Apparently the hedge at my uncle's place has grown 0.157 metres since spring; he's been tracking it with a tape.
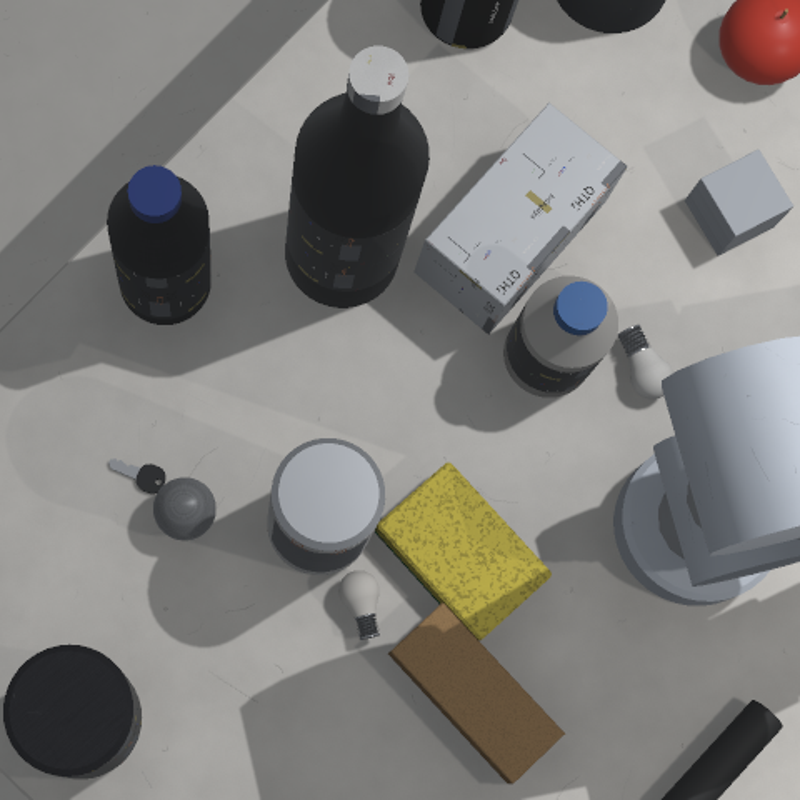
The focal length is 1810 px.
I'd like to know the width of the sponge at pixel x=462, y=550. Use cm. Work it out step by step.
Depth: about 113.4 cm
Edge pixels: (423, 587), (500, 517)
Span in pixels = sqrt((500 - 423)^2 + (587 - 517)^2) = 104 px
Real span = depth * span in pixels / focal length = 113.4 * 104 / 1810 = 6.5 cm
